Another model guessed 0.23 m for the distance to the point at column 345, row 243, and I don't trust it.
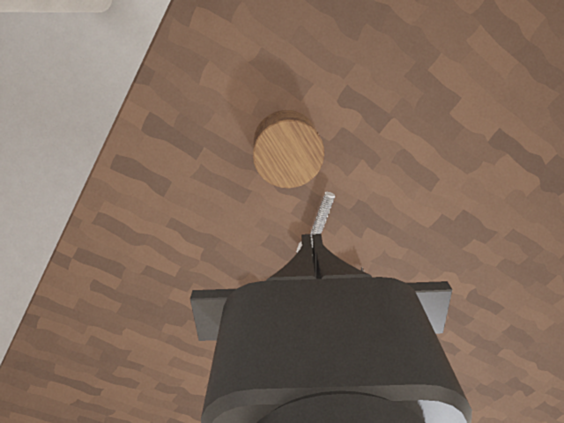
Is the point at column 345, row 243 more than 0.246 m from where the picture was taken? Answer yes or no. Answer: yes
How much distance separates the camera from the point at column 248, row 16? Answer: about 0.221 m
